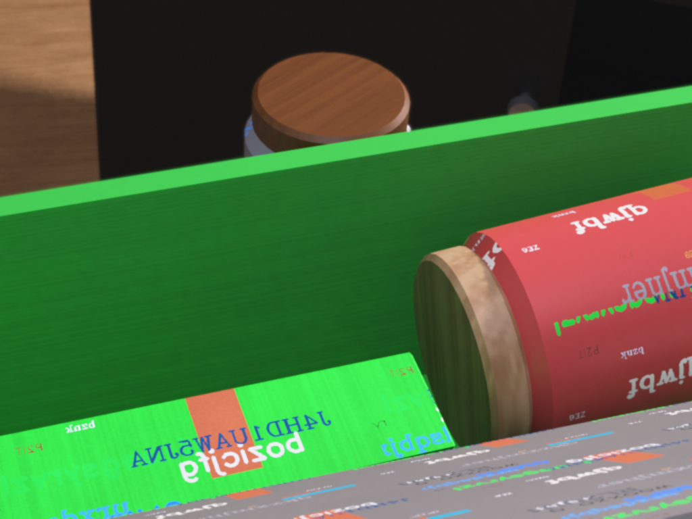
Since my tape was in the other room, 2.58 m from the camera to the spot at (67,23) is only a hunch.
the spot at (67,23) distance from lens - 2.46 m.
